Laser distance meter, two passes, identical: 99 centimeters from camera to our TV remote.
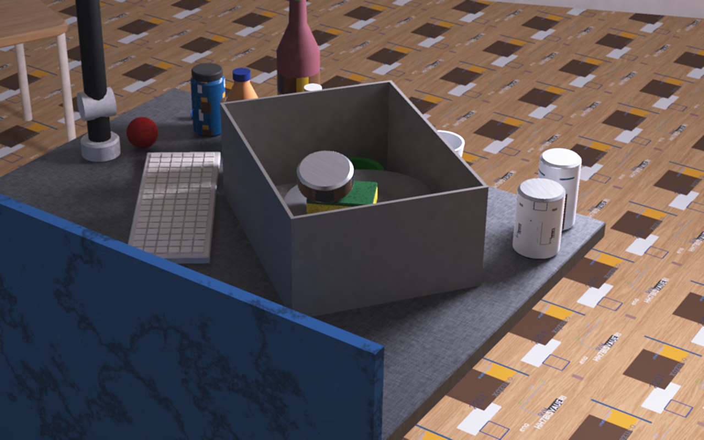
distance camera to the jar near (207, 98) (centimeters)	236
